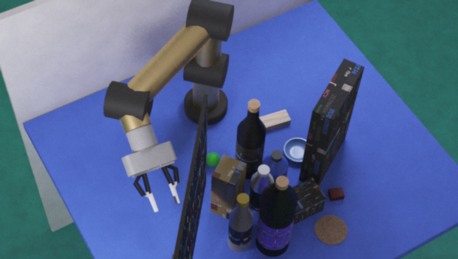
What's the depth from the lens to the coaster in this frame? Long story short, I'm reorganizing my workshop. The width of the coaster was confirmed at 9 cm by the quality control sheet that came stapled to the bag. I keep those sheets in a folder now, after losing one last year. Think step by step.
Actual span = 9.0 cm (given)
Edge pixels: (314, 229), (347, 229)
Apparent span = 347 - 314 = 33 px
Focal length ≈ 820 px
Distance from the camera = focal length × actual span / apparent span = 820 × 9.0 / 33 = 223.6 cm
